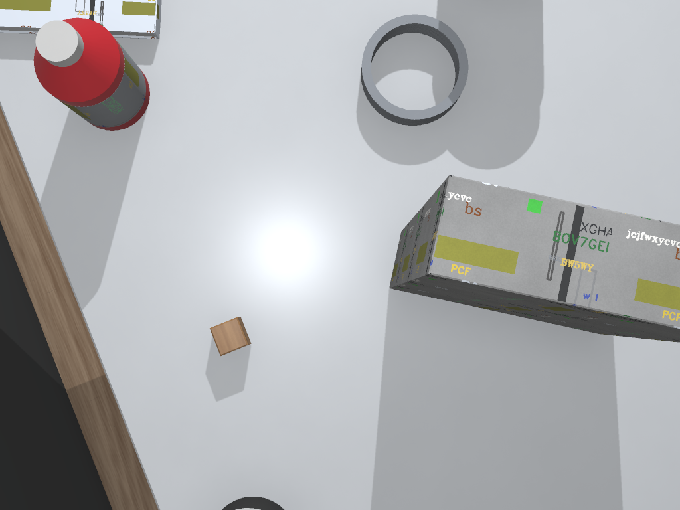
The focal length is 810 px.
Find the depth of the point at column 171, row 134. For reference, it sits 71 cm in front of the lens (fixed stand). 71 cm
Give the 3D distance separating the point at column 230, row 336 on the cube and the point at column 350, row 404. approximately 11.9 cm
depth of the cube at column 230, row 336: approximately 67.4 cm
